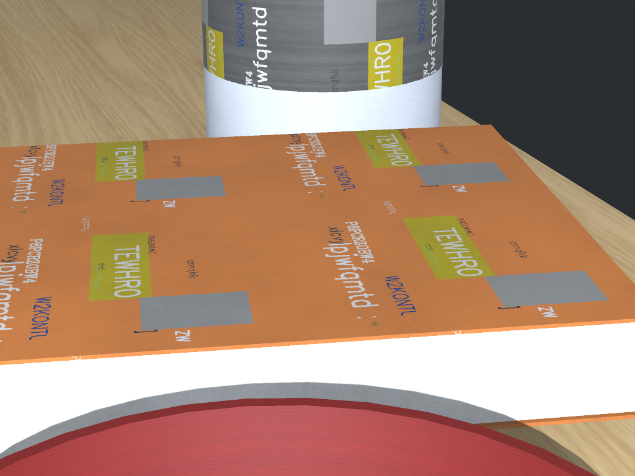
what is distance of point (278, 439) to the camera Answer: 10 inches
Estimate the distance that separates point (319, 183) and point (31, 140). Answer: 7 inches
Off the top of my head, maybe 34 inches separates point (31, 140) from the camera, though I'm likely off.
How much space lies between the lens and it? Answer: 20 inches
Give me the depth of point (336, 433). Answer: 10 inches
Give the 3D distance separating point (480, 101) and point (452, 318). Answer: 36 inches
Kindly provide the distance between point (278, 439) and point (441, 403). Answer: 3 inches
